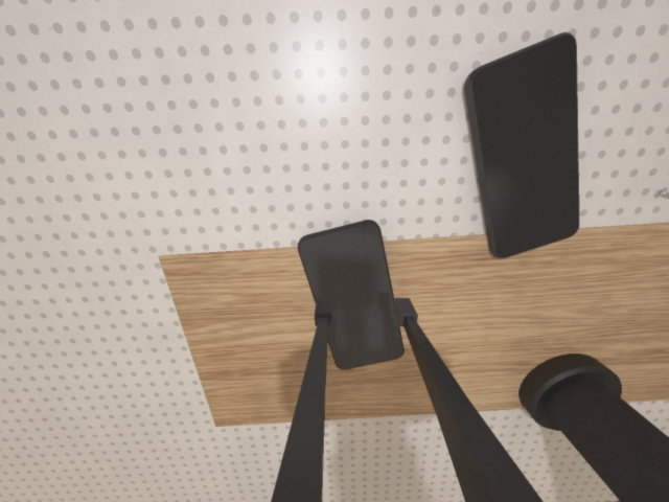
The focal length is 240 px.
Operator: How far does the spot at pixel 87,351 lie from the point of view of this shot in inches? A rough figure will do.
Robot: 10 in
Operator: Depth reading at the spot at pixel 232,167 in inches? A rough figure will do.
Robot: 7 in
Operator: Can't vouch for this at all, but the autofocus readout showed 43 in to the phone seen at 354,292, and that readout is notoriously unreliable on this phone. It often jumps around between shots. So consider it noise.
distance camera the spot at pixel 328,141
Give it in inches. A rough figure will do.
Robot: 7 in
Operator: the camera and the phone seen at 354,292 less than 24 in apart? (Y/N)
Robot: Y
